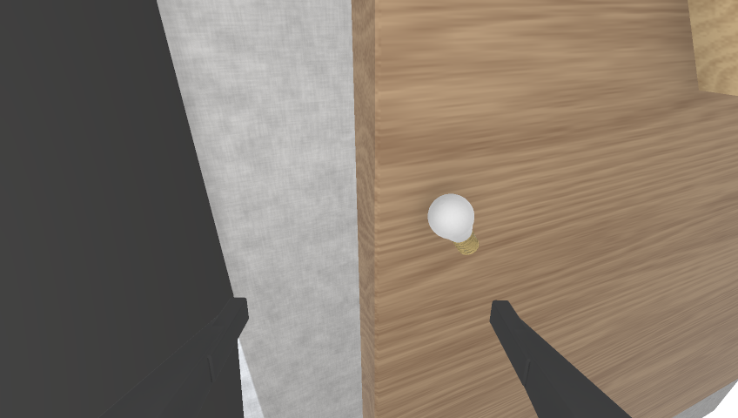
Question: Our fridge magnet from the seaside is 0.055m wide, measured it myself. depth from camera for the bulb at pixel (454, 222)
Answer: About 0.16m.

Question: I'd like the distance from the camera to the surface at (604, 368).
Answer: Somewhere near 0.378m.

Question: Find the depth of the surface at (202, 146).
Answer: Around 0.722m.

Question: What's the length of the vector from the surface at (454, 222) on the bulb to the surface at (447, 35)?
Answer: That's roughly 0.079m.

